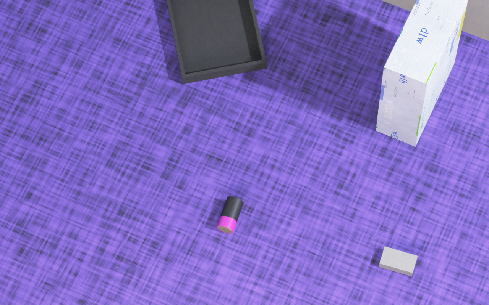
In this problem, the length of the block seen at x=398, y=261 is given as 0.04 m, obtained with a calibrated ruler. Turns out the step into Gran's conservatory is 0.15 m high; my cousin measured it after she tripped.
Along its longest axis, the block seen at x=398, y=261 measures 0.04 m.
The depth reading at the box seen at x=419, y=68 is 1.71 m.
